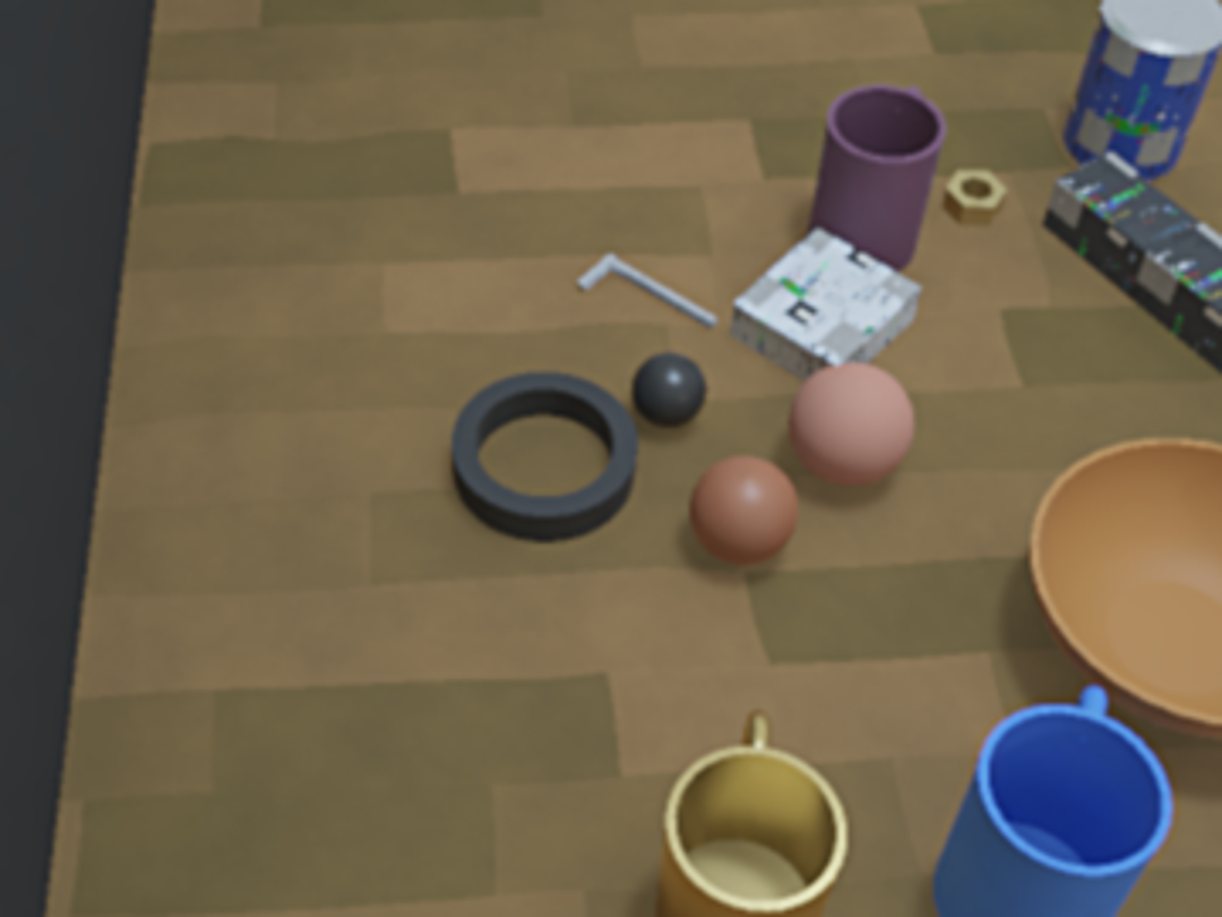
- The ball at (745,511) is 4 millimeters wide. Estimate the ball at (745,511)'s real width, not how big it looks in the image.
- About 53 millimeters, going by the photo. Is 4 millimeters a typo?
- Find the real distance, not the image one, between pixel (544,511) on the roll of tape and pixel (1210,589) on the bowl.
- ~349 millimeters
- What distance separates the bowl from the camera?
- ~917 millimeters
